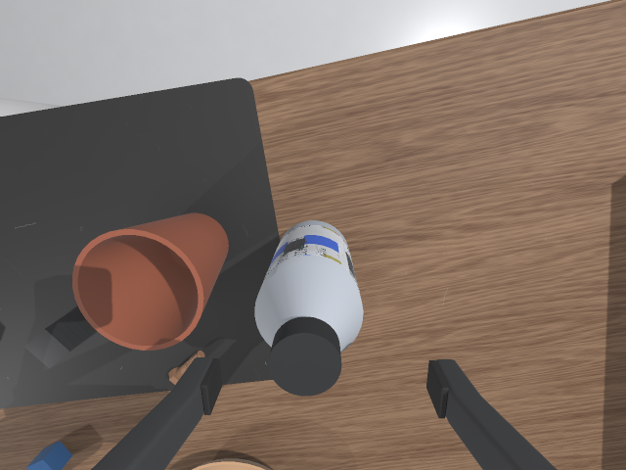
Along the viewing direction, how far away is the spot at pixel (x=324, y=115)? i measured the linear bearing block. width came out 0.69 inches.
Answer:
9.5 inches
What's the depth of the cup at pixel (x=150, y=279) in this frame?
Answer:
9.4 inches
